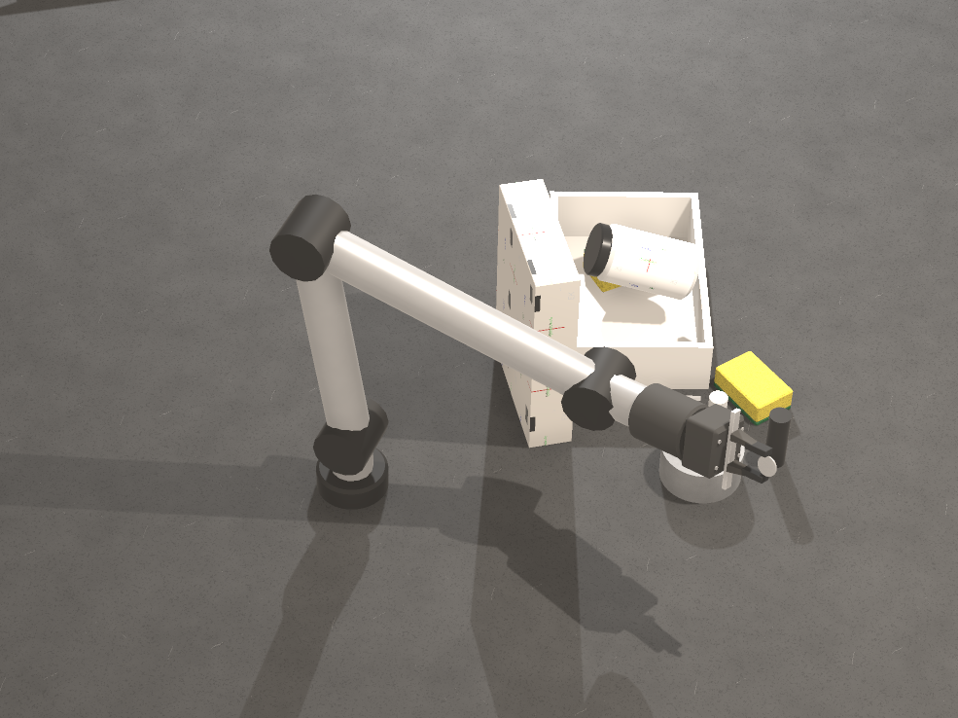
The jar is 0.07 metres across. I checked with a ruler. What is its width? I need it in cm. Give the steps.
True size = 7.0 cm (given)
So the width is 7.0 cm.
